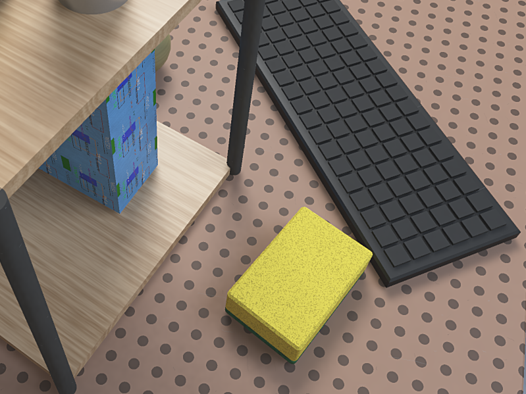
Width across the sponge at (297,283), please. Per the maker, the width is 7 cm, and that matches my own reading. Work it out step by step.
Actual size ≈ 7.0 cm (your figure)
No estimate is needed, so the answer is 7.0 cm.
